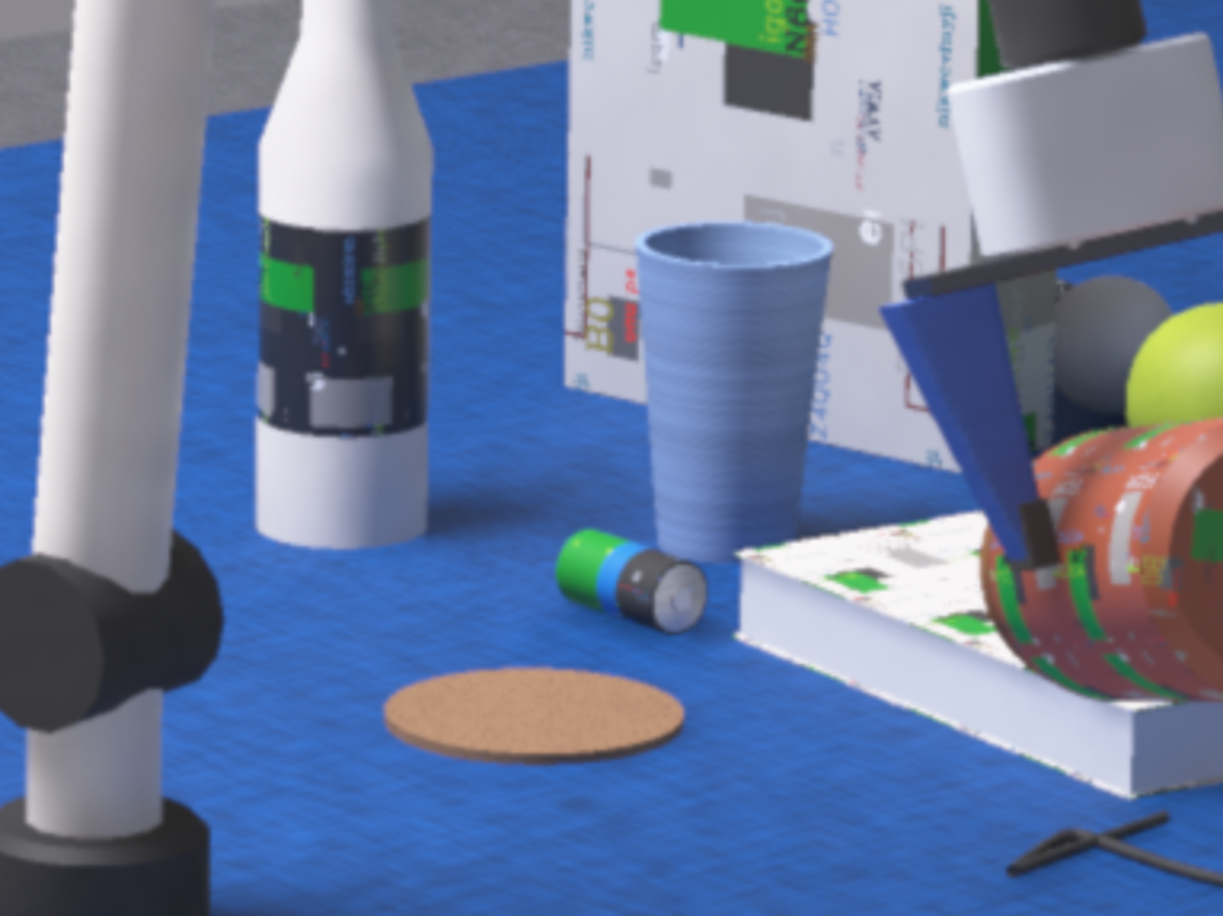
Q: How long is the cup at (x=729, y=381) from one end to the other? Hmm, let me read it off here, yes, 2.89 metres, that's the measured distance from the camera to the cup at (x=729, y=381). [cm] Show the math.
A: Distance from the camera ≈ 289.0 cm (given)
Endpoints: (734, 225), (734, 560)
Size in the image = 560 − 225 = 335 px
Focal length ≈ 8210 px
True size = distance from the camera × size in the image / focal length = 289.0 × 335 / 8210 = 11.8 cm
